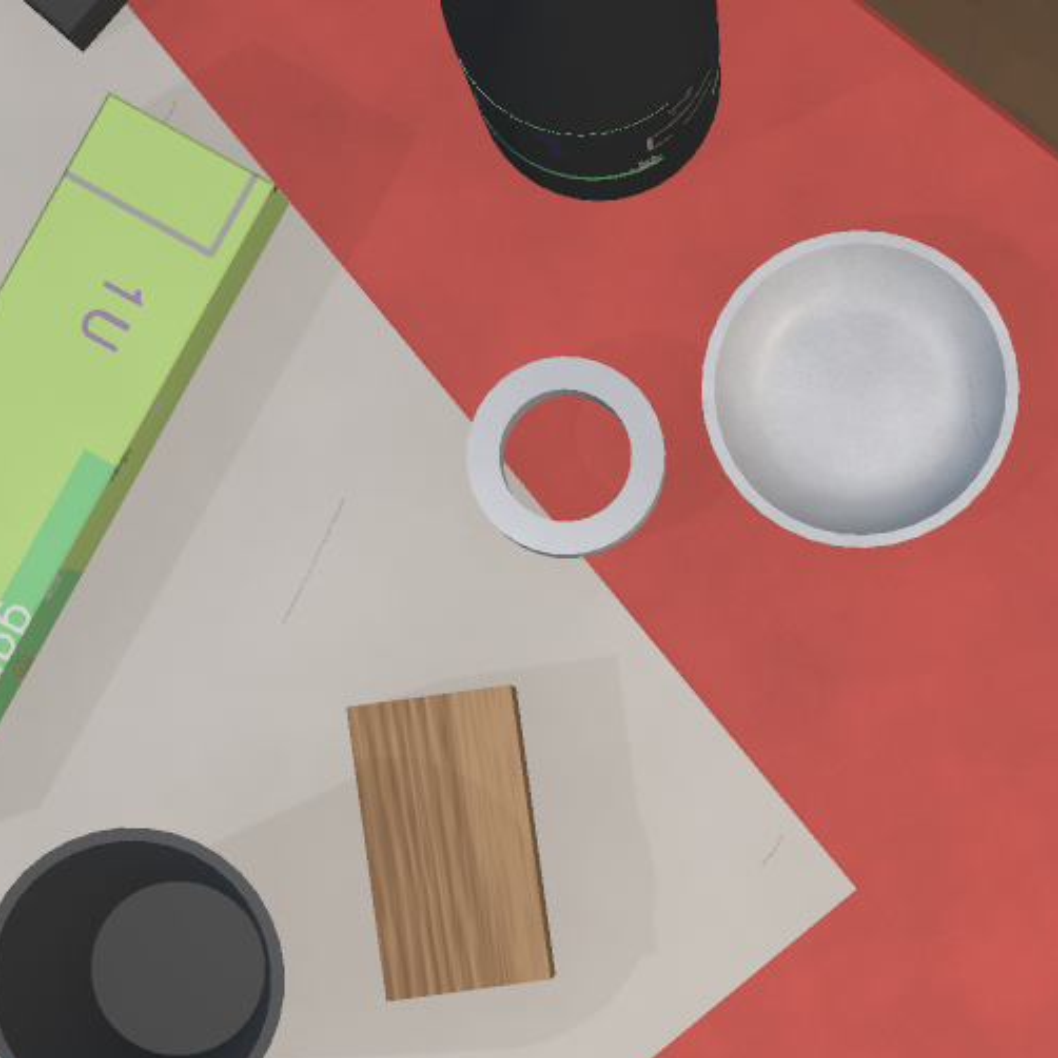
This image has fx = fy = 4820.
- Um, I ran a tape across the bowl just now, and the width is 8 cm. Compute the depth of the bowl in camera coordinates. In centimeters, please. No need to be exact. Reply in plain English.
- Seen from the camera, the bowl lies at a depth of 124 cm.
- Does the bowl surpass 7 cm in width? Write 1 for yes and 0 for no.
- 1
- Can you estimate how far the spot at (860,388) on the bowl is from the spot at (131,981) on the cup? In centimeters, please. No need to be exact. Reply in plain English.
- From the spot at (131,981) on the cup to the spot at (860,388) on the bowl it is 24 cm.
